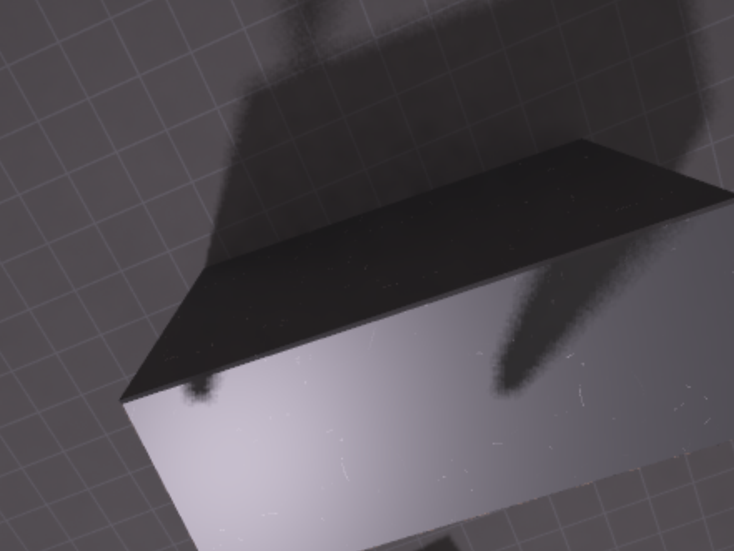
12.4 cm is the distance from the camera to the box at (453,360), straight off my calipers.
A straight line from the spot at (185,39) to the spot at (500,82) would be 8.6 cm long.
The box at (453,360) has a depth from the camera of 12.4 cm.
